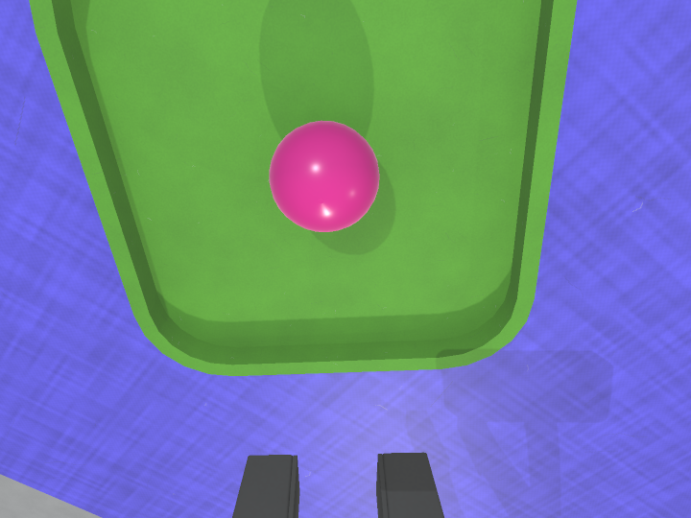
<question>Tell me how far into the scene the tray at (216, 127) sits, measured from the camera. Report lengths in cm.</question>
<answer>Around 21.8 cm</answer>
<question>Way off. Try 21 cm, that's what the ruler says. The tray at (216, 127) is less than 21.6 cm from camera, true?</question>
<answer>Yes</answer>
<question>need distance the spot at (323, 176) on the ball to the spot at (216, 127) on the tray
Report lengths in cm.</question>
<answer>Around 6 cm</answer>
